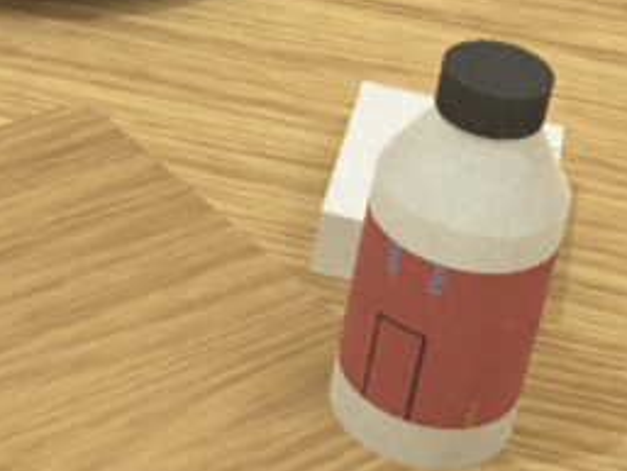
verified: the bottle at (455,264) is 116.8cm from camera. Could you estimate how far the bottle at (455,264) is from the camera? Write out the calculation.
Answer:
Depth ~ 116.8 cm (your figure)
So the depth is 116.8 cm.
